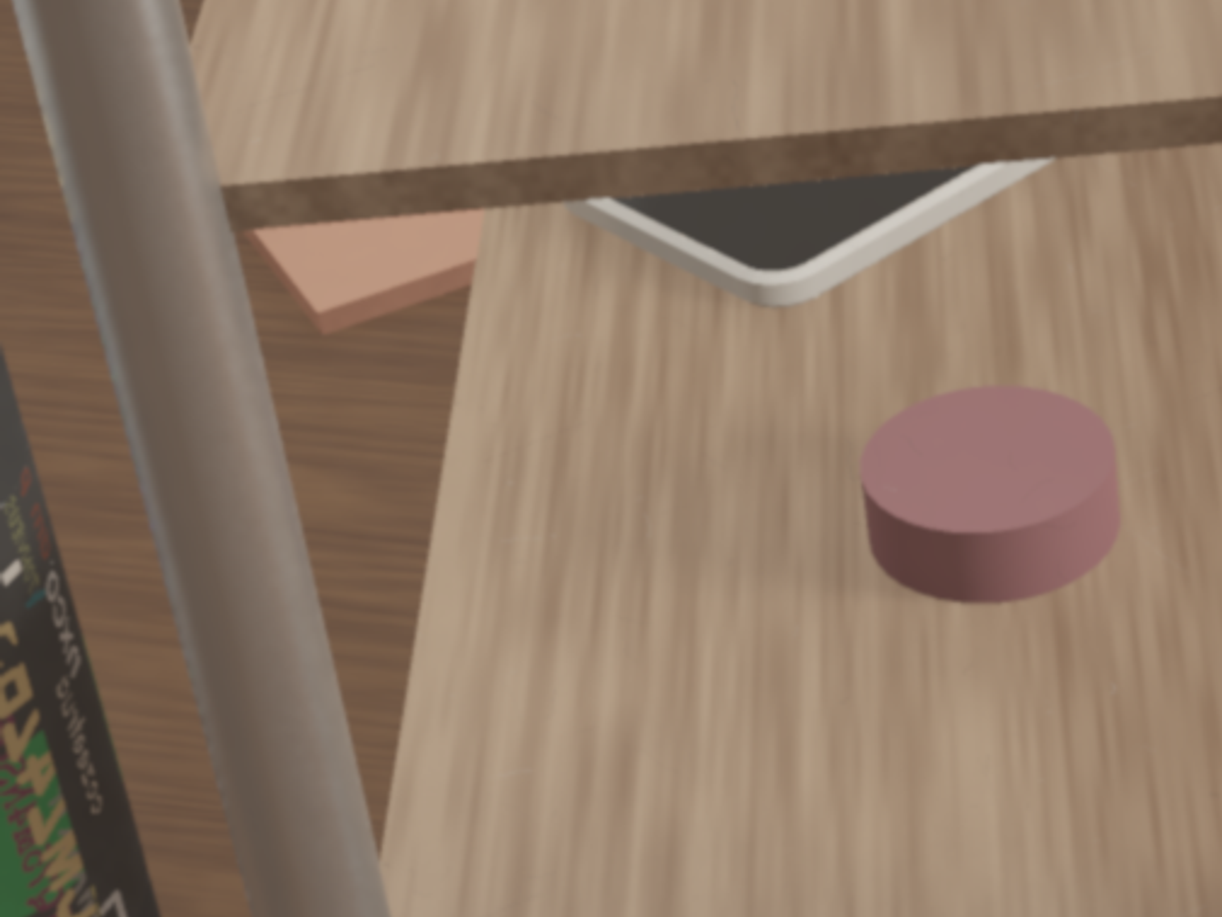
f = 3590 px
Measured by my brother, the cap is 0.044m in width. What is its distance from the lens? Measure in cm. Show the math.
Actual span = 4.4 cm (from the question)
Endpoints: (866, 507), (1116, 482)
Span in pixels = √((1116 − 866)² + (507 − 482)²) = 251 px
Distance = focal length × actual span / span in pixels = 3590 × 4.4 / 251 = 62.9 cm
